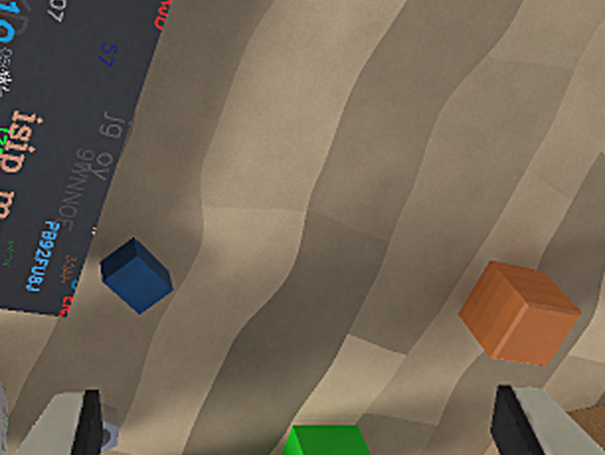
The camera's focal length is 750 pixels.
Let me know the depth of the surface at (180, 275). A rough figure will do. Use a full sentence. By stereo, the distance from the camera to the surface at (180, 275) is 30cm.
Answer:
The camera sees the surface at (180, 275) at a depth of 30cm.
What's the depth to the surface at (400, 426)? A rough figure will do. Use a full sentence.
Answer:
The surface at (400, 426) is at a depth of 39cm.
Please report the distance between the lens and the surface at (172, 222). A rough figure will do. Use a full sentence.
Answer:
Measured from the camera, the surface at (172, 222) is 28cm away.
